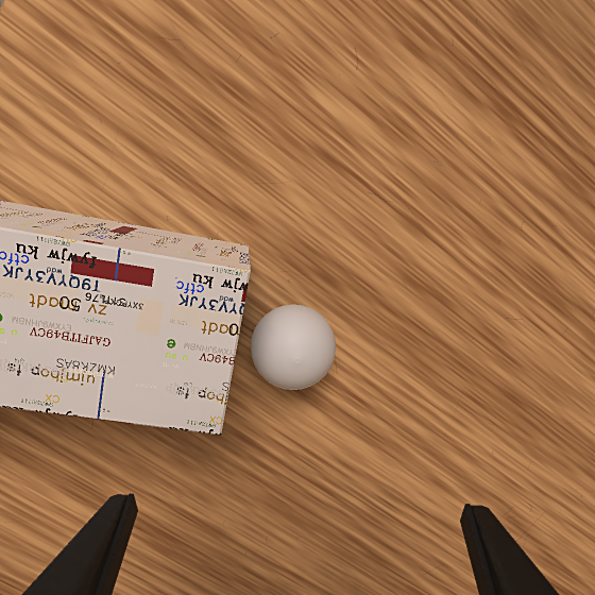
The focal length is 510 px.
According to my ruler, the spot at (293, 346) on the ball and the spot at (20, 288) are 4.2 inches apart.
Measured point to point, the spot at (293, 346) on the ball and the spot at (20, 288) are 4.2 inches apart.
